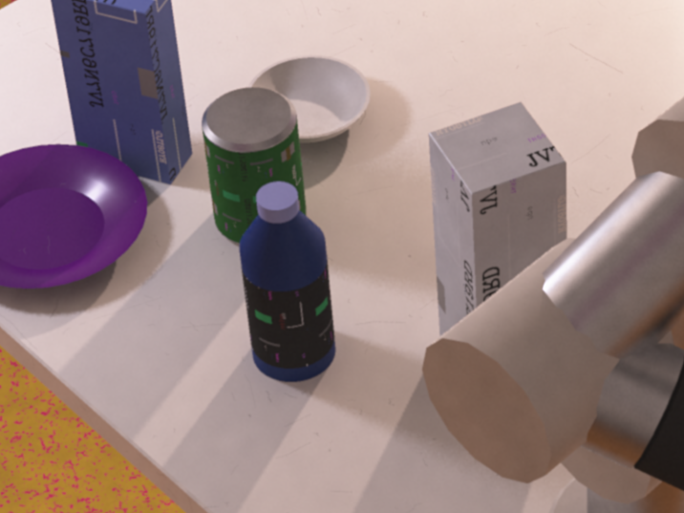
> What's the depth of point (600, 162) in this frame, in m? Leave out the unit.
2.23
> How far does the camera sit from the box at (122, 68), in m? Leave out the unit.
2.17
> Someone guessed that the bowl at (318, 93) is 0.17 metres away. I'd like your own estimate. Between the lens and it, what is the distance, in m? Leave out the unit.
2.31
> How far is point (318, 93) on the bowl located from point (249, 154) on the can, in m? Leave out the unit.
0.21
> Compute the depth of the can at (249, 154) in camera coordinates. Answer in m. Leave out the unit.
2.11
